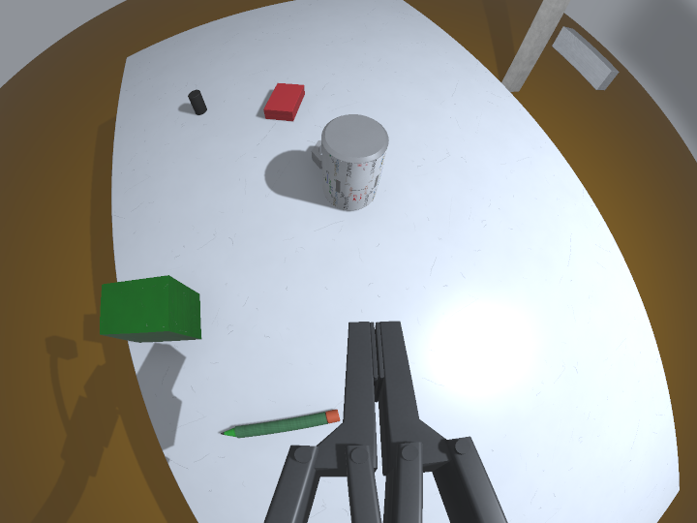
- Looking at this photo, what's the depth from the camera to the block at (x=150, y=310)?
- 25.9 cm, roughly.
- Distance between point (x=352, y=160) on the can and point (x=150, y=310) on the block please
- Looks like 25.8 cm.
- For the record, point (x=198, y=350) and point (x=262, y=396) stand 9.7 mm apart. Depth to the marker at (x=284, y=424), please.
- 29.4 cm.
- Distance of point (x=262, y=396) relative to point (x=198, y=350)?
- That 9.7 mm doesn't fit this picture. I'd estimate 9.7 cm.
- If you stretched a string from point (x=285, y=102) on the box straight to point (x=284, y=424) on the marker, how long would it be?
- approx 45.8 cm
